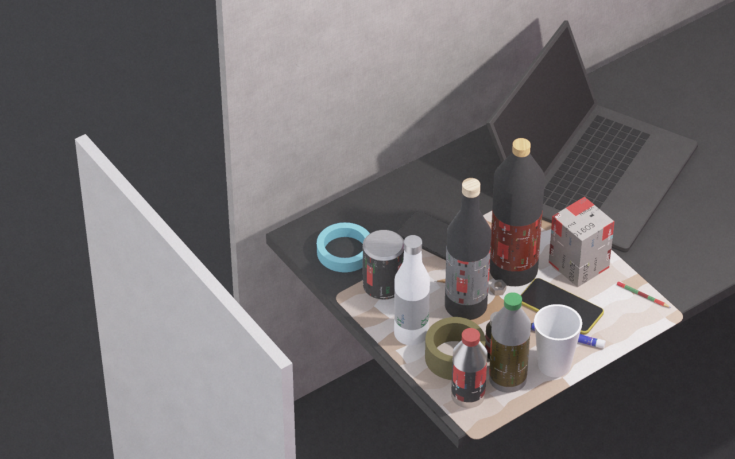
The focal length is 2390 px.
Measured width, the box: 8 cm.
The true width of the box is 8 cm.
